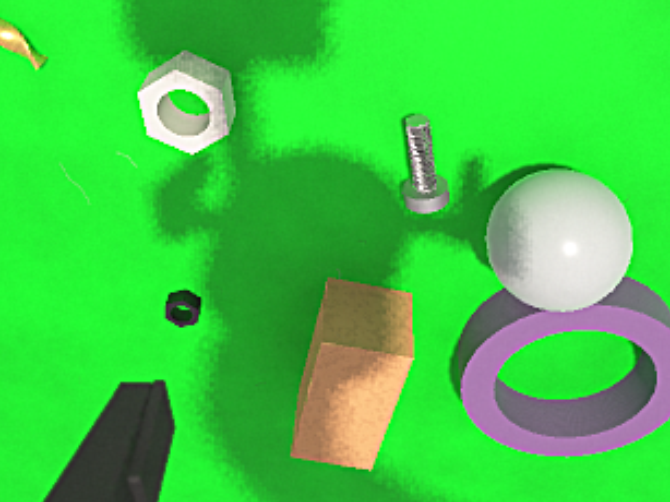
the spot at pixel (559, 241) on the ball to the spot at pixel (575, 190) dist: 0.8 inches
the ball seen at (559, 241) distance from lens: 10.9 inches
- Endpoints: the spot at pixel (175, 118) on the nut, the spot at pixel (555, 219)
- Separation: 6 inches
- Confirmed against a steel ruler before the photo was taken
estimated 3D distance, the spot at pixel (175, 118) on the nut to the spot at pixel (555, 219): 6 inches
